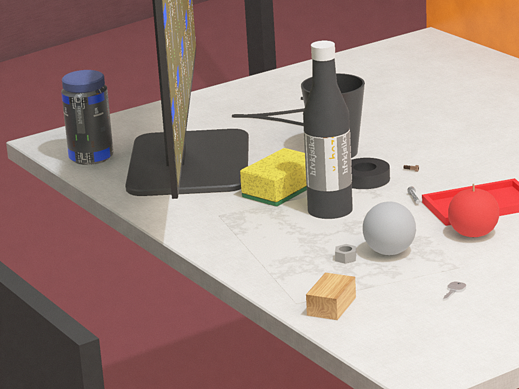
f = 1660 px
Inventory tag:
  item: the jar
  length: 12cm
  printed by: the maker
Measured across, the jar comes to 6cm.
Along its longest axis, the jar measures 12cm.
